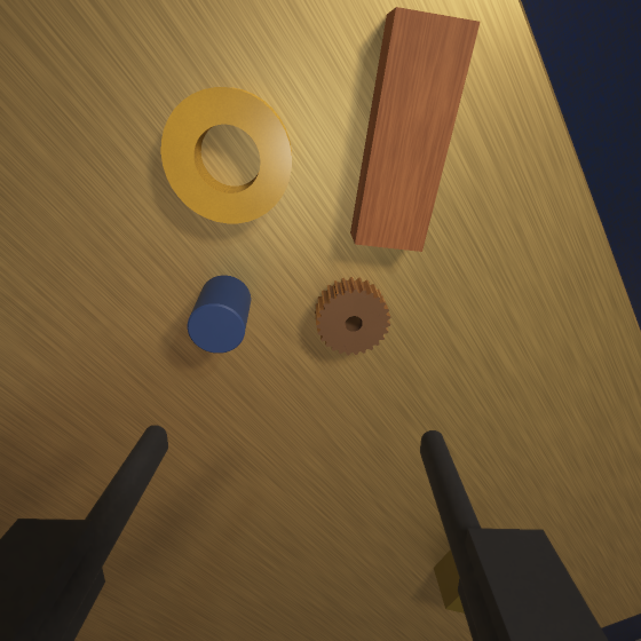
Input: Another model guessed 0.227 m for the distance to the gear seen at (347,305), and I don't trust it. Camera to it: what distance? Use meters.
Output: 0.251 m.
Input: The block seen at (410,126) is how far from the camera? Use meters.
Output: 0.206 m.
